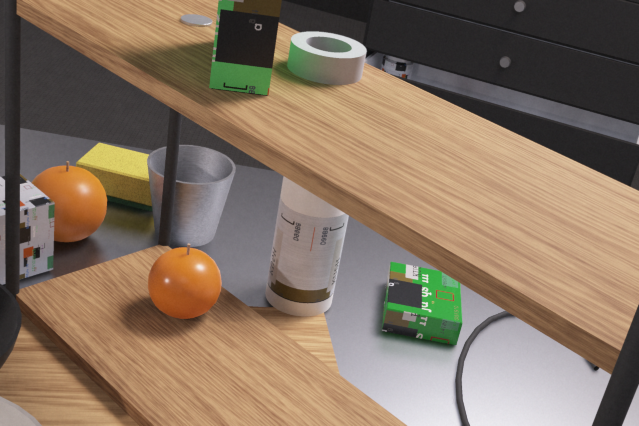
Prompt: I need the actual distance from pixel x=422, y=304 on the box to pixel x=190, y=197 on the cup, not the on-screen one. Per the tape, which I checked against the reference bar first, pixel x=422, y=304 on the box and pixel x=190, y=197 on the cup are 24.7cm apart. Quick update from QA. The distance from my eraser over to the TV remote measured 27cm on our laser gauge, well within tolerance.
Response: 24.7cm

